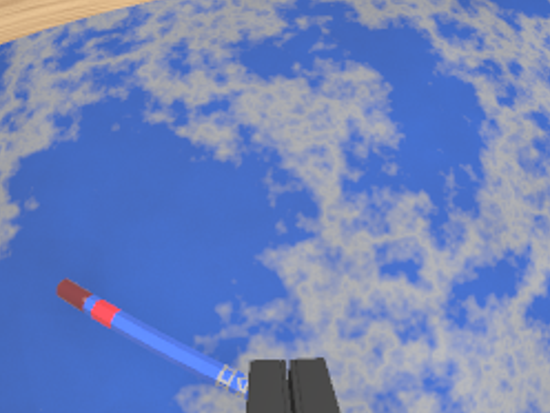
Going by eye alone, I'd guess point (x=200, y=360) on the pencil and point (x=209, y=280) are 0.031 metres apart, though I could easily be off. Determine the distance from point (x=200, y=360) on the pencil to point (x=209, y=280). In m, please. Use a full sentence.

A string stretched from point (x=200, y=360) on the pencil to point (x=209, y=280) would measure 0.027 metres.

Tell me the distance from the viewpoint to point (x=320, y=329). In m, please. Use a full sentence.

The z-distance from the camera to point (x=320, y=329) is 0.129 metres.

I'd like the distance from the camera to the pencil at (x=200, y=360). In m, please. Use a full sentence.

In camera coordinates, the pencil at (x=200, y=360) has a depth of 0.118 metres.

